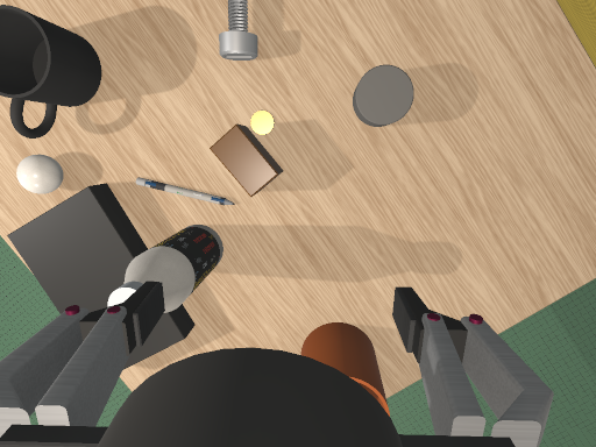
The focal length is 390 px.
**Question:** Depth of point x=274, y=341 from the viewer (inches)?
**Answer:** 18.5 inches

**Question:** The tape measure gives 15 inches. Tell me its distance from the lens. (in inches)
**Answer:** 15 inches

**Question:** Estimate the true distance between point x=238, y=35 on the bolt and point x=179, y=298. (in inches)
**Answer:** 7.9 inches

